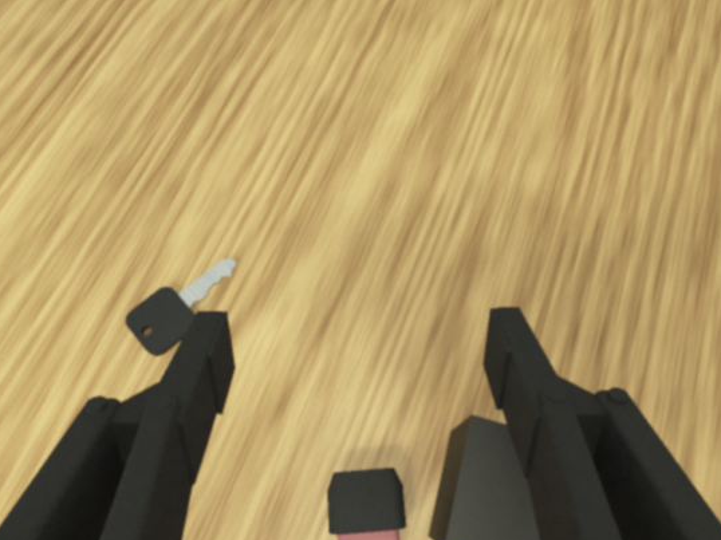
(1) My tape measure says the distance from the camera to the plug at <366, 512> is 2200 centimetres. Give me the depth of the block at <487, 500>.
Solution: The depth is 15.7 centimetres.
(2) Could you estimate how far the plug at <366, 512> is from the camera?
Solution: It looks closer to 19.1 centimetres, so I'd double-check that 2200 centimetres.
